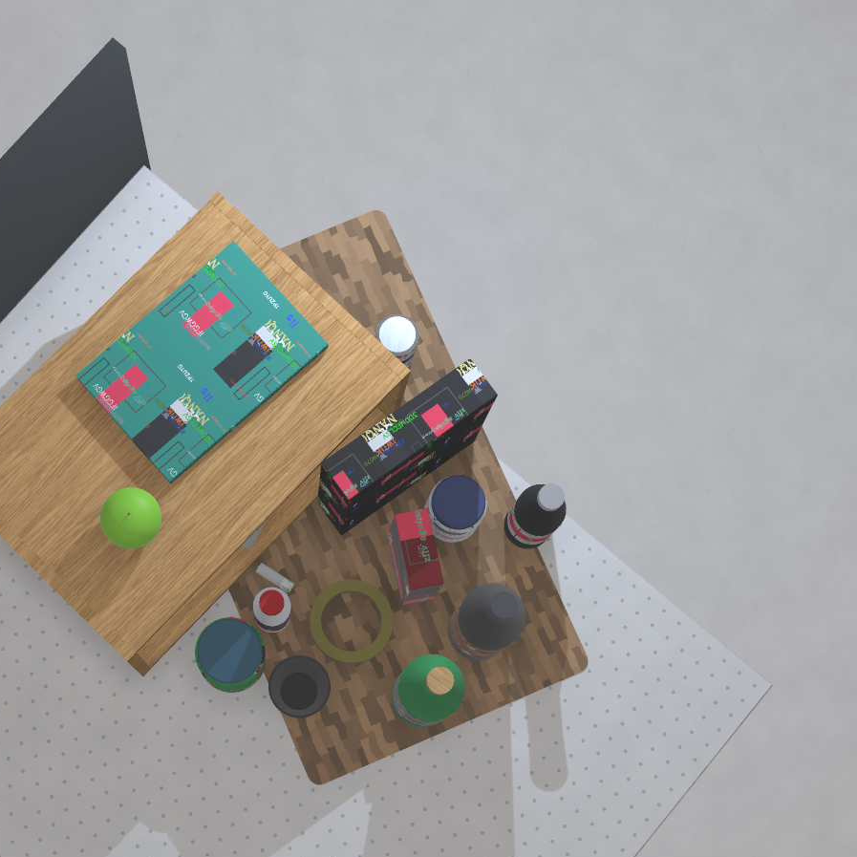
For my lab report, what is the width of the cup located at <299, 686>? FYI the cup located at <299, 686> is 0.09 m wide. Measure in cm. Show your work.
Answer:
True span ~ 9.0 cm (given)
Answer: 9.0 cm
